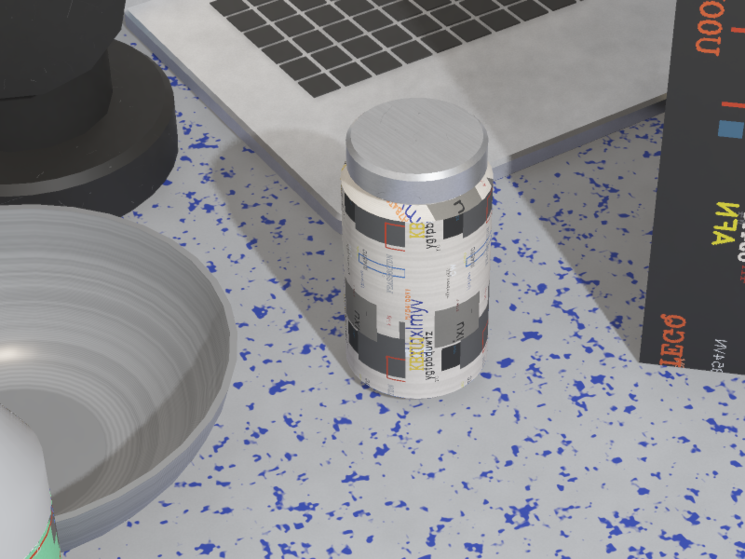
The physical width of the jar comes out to 6 centimetres.
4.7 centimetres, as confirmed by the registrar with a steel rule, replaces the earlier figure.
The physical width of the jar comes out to 4.7 centimetres.
